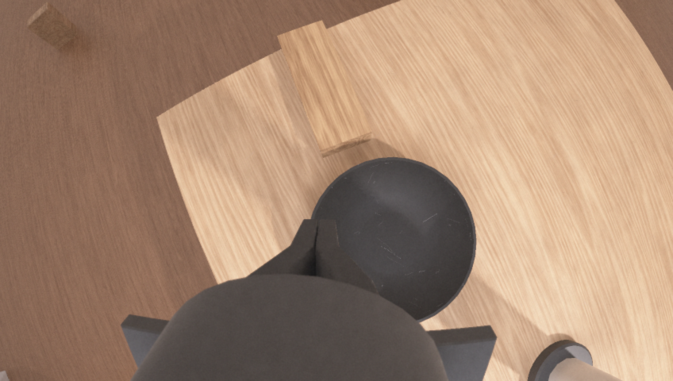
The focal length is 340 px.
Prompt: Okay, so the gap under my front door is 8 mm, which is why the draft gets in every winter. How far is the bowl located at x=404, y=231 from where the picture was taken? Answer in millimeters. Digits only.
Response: 354

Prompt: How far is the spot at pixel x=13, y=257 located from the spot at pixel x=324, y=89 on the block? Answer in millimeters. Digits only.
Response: 1928

